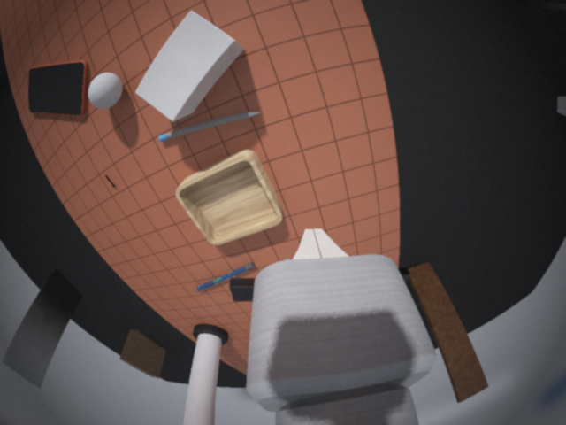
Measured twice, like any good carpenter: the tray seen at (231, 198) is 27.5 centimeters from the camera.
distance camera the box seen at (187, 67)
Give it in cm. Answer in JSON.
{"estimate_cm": 14.6}
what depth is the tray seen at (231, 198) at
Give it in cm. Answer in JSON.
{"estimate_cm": 27.5}
